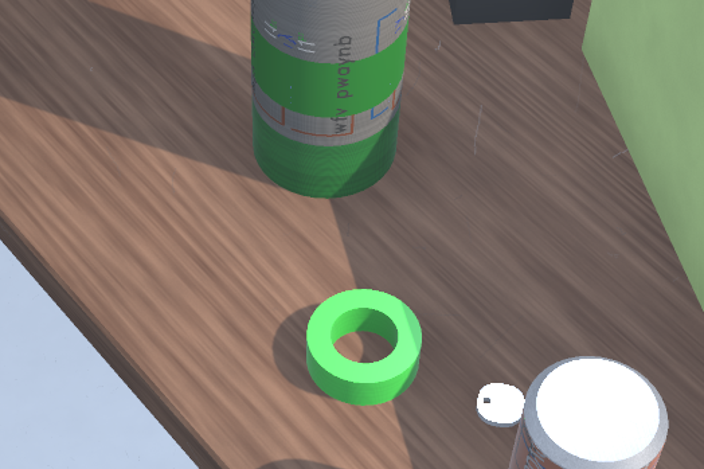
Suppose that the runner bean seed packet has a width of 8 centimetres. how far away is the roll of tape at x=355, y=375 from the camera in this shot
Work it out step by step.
Physical size ≈ 5.3 cm
Edges: (306, 347), (419, 347)
Apparent size = 419 − 306 = 113 px
Focal length ≈ 1590 px
Depth = focal length × physical size / apparent size = 1590 × 5.3 / 113 = 74.6 cm
